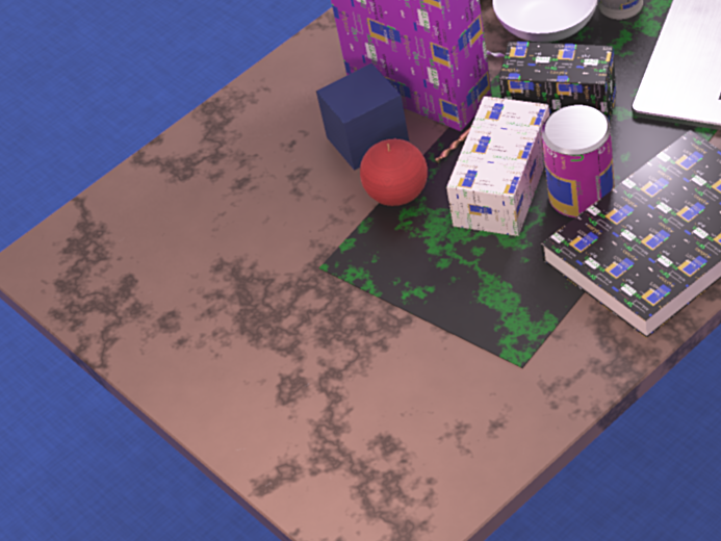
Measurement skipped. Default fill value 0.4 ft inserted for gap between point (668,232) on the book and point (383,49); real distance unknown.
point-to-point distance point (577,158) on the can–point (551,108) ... 0.5 ft.
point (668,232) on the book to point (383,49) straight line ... 1.3 ft.
